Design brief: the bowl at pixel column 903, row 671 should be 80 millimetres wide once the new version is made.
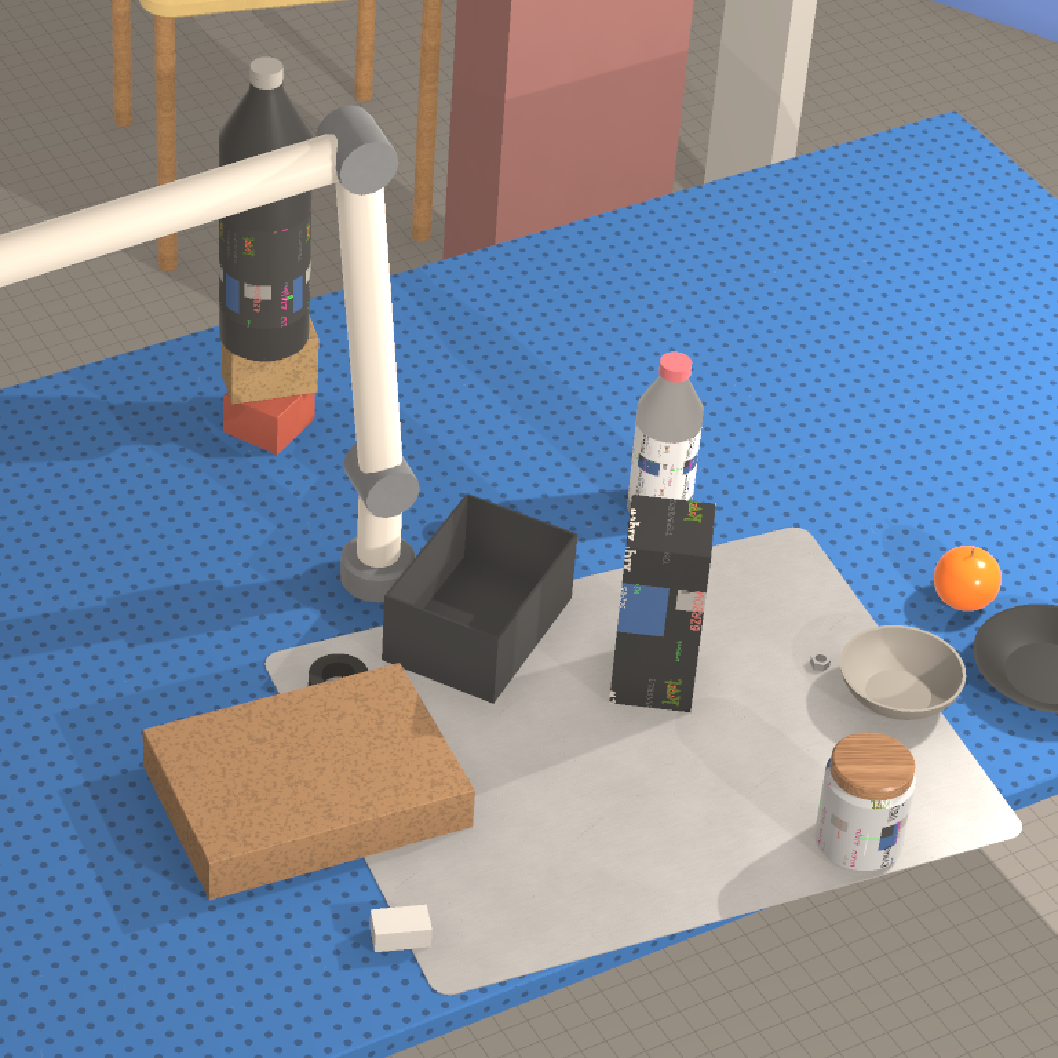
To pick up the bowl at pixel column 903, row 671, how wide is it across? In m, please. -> 0.11 meters
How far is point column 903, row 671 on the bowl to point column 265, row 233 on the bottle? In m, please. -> 0.72 meters
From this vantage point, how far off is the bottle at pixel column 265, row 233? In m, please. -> 3.03 meters
